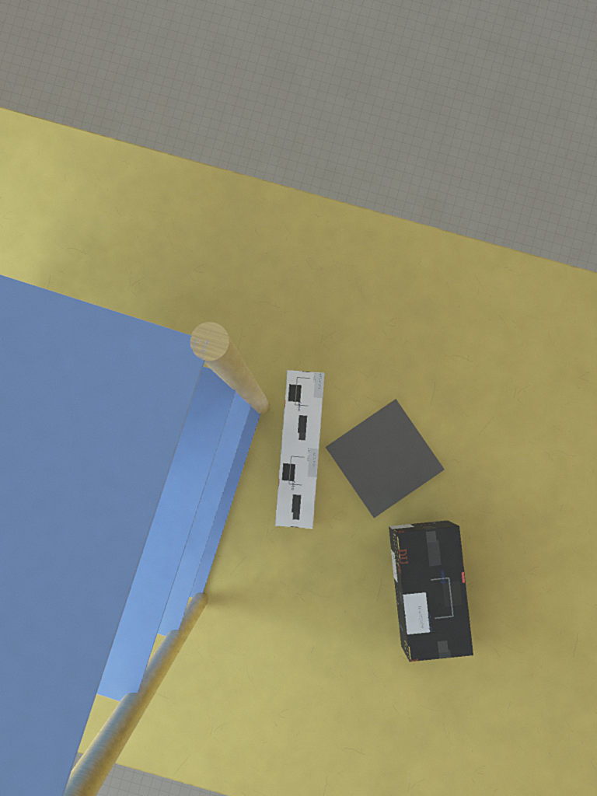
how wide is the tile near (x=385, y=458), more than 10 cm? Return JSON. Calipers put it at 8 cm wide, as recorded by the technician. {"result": false}
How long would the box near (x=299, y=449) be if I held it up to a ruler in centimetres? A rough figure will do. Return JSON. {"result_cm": 14}
